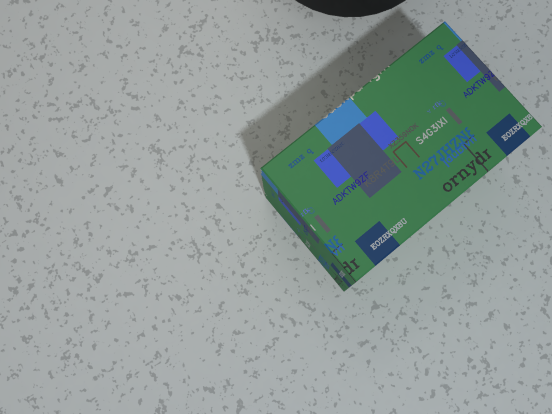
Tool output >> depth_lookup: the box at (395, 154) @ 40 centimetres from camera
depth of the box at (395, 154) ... 40 centimetres.
